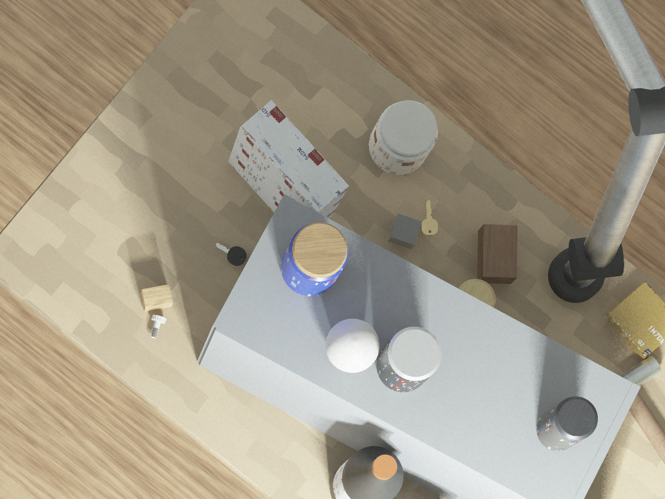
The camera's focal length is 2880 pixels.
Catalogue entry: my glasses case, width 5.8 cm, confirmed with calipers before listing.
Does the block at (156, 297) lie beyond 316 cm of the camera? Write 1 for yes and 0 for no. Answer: 1
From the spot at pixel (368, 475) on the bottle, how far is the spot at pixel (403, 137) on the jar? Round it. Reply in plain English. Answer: Straight-line distance, the spot at pixel (368, 475) on the bottle to the spot at pixel (403, 137) on the jar: 49 cm.
